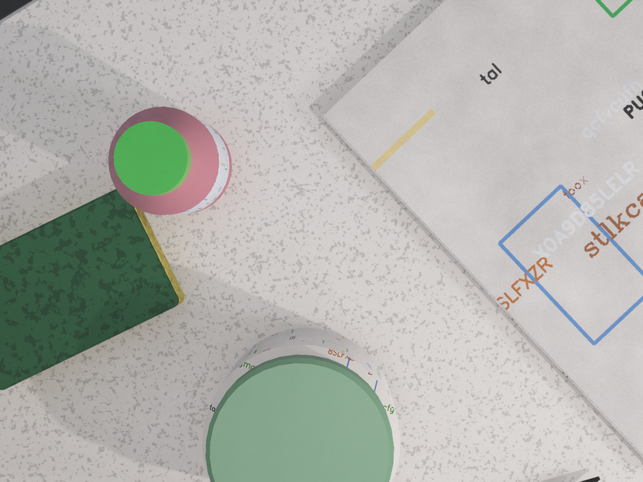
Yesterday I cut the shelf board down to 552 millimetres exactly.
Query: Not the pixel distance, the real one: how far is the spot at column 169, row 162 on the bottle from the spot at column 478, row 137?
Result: ~166 millimetres
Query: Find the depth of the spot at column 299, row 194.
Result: It's roughly 594 millimetres from the lens.
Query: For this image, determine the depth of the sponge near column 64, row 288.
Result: Estimated at 570 millimetres.
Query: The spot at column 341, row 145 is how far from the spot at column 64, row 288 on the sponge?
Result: About 150 millimetres apart.
